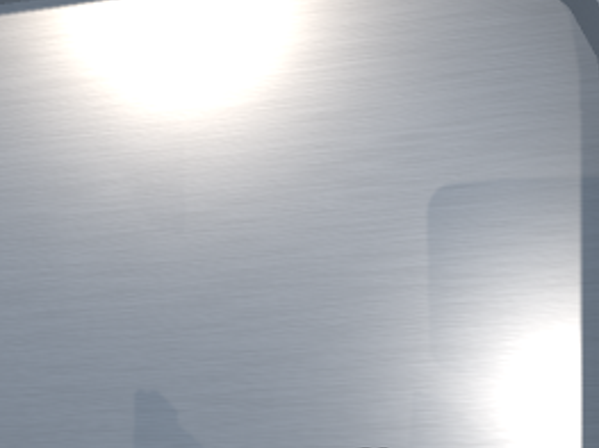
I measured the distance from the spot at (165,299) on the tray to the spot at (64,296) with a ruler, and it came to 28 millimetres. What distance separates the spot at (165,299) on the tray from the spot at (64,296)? A string stretched from the spot at (165,299) on the tray to the spot at (64,296) would measure 28 millimetres.
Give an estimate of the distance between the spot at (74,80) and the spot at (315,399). Straight-line distance, the spot at (74,80) to the spot at (315,399): 106 millimetres.
